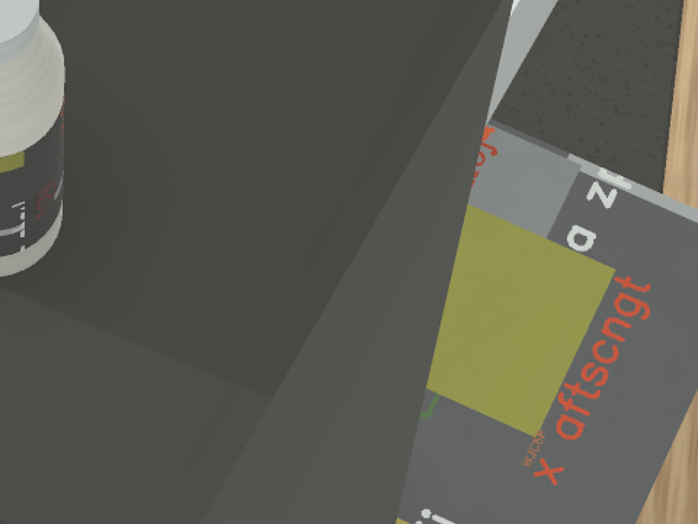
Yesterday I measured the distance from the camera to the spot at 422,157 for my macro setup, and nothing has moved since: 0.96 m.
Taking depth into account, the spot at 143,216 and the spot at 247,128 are 0.03 m apart.
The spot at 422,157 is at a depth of 0.96 m.
